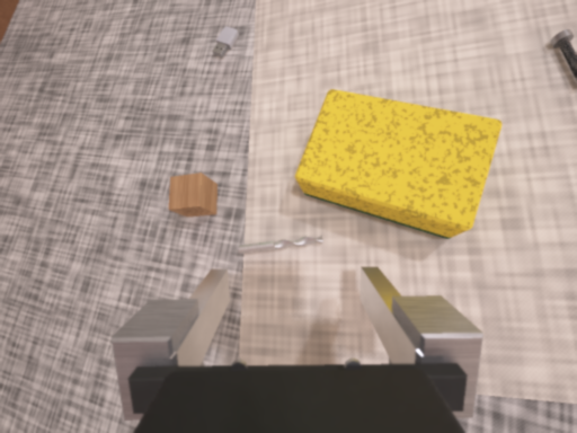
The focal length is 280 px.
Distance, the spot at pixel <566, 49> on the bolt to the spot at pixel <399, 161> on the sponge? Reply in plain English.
Around 157 millimetres, point to point.

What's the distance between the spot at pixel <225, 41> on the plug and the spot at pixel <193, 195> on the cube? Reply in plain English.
169 millimetres or so.

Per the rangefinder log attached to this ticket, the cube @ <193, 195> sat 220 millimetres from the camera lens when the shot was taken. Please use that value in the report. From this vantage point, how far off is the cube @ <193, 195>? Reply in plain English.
The stated value is 220 millimetres.

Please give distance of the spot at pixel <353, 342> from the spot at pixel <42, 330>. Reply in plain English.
It comes to 285 millimetres.

